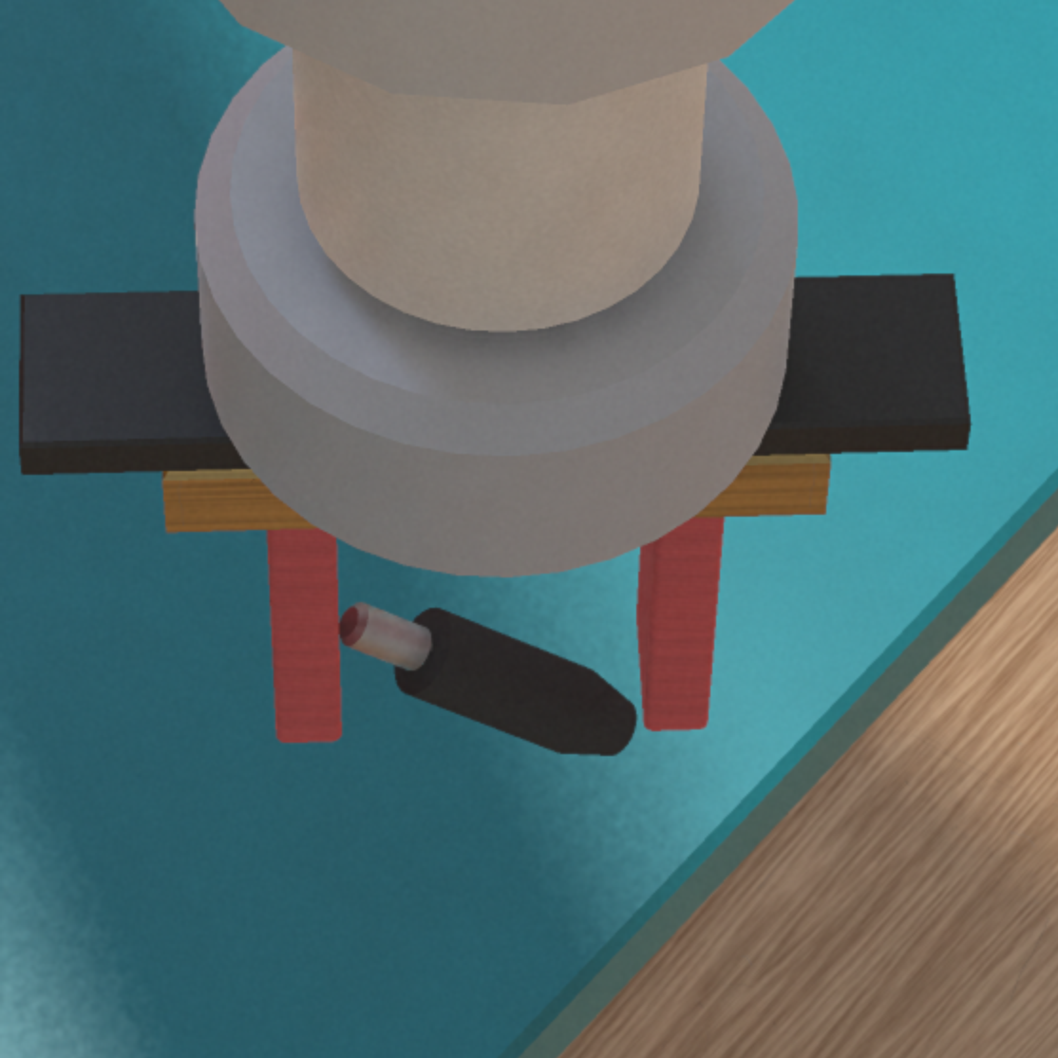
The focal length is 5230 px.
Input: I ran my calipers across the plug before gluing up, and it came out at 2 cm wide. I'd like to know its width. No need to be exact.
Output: 2 cm wide.
